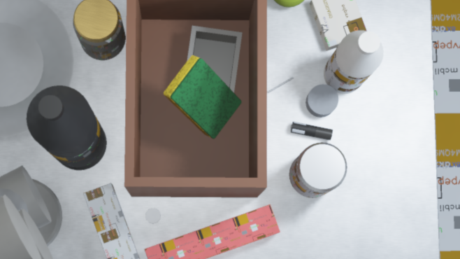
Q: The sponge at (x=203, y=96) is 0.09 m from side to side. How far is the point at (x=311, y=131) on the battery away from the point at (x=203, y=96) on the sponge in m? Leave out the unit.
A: 0.24
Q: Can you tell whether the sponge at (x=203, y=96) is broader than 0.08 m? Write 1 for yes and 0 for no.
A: 1
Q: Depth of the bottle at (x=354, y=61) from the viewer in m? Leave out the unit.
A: 1.5
